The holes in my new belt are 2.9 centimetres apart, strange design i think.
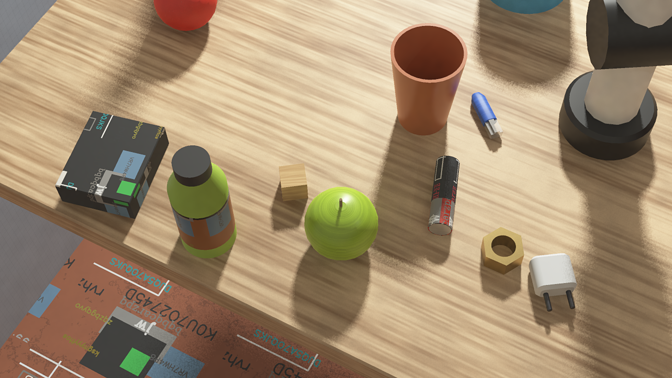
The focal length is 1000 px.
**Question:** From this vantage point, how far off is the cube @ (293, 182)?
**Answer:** Approximately 86.4 centimetres.

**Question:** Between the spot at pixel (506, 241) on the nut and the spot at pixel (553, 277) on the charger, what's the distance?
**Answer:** Approximately 5.3 centimetres.

